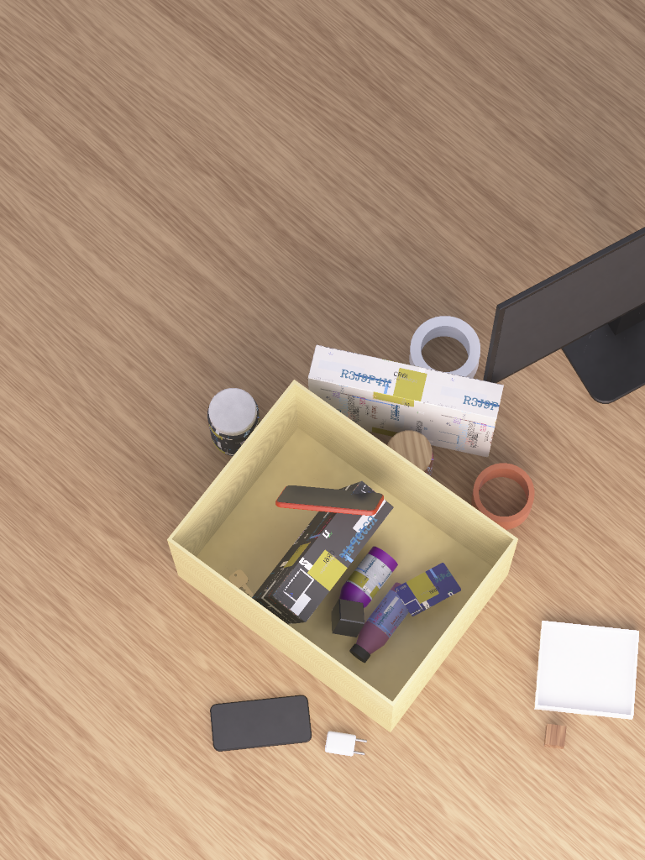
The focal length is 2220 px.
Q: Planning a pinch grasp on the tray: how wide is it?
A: about 0.15 m
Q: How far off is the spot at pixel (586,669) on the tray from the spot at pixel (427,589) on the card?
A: about 0.27 m
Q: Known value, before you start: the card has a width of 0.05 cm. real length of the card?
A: about 0.08 m
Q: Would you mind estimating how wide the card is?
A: It looks closer to 0.05 m, so I'd double-check that 0.05 cm.
